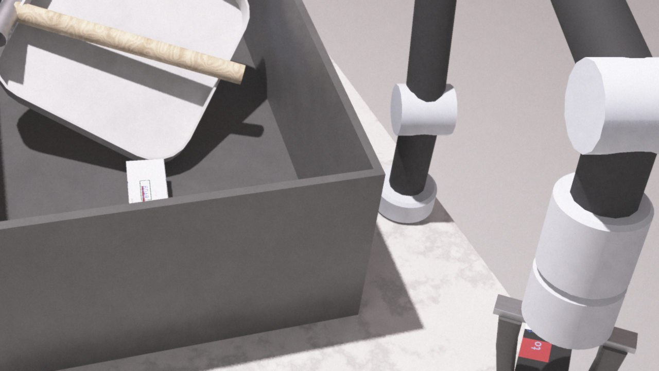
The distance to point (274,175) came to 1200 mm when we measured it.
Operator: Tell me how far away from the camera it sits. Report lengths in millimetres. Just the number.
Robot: 1200
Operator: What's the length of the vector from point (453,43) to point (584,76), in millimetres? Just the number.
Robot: 2571
